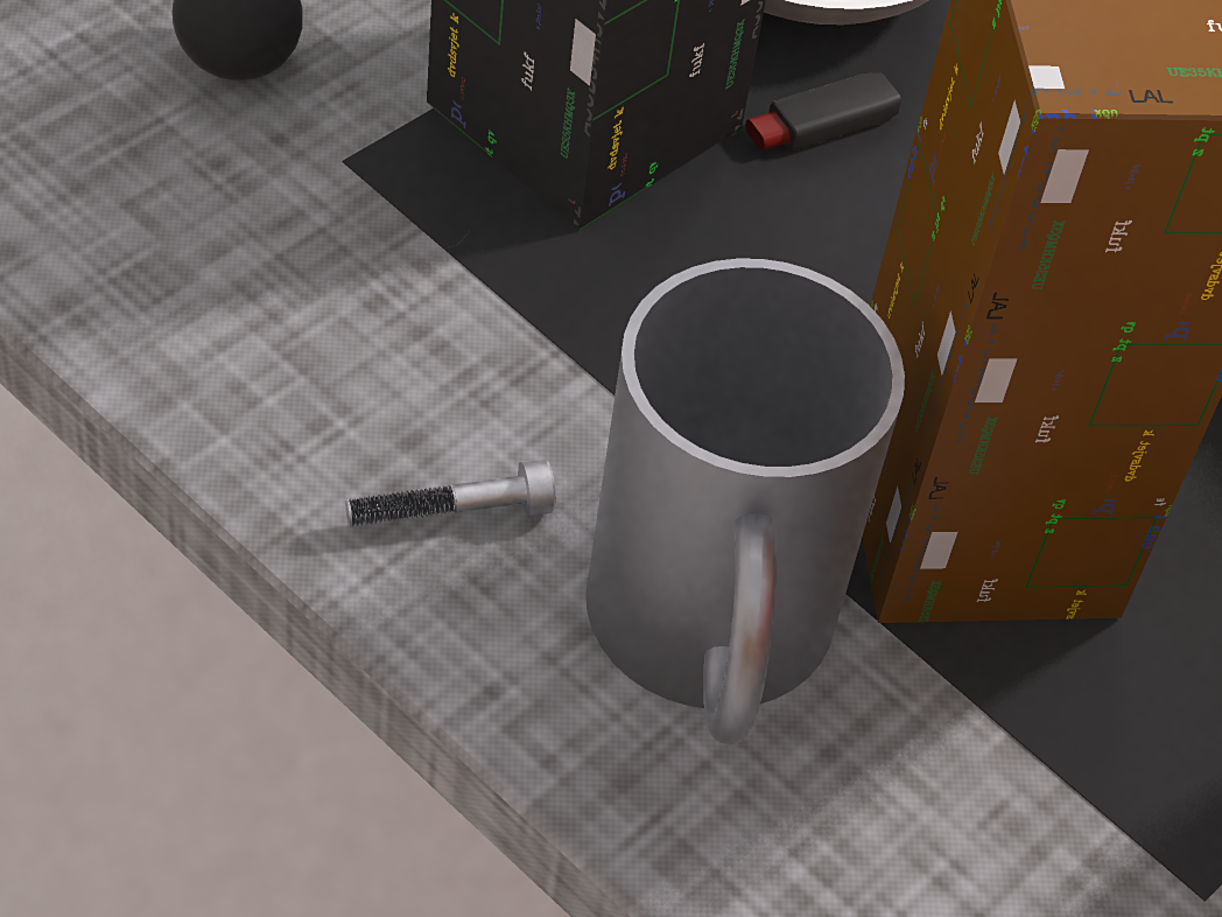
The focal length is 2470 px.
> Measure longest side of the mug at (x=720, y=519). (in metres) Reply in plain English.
The true length of the mug at (x=720, y=519), not its pixel size, is 0.12 metres.
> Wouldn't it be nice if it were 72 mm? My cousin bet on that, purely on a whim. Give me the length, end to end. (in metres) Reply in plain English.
The longest visible dimension of the mug at (x=720, y=519) is 0.12 metres.
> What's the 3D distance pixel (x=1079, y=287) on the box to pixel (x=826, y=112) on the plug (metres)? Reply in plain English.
A straight line from pixel (x=1079, y=287) on the box to pixel (x=826, y=112) on the plug would be 0.228 metres long.
